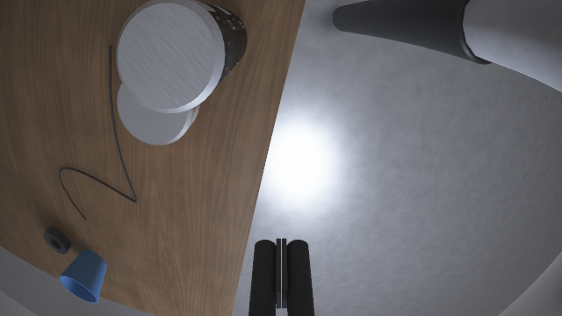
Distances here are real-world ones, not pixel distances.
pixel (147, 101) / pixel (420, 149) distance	108.9 cm
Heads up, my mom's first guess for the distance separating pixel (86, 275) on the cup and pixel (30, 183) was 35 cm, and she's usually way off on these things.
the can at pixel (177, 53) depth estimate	11.6 cm
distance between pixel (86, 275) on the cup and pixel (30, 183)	19.7 cm
